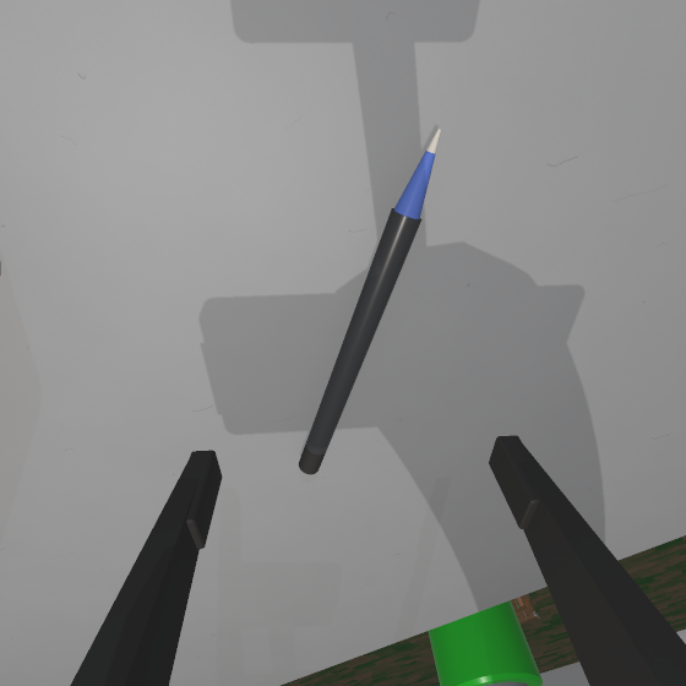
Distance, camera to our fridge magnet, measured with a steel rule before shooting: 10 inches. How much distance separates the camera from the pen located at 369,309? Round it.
5 inches

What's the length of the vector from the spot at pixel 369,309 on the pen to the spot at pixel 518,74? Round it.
3 inches

